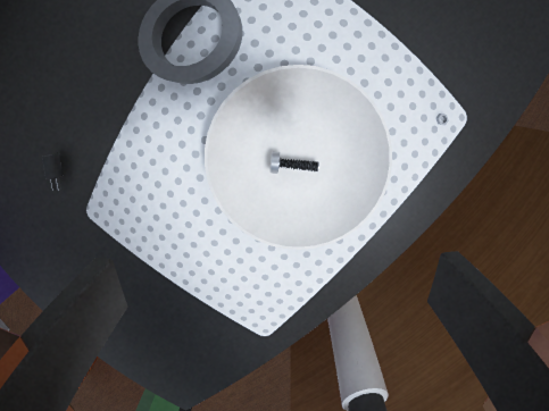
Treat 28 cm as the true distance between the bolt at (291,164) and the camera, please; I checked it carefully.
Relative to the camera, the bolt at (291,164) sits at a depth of 28 cm.
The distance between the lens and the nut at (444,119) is 27 cm.
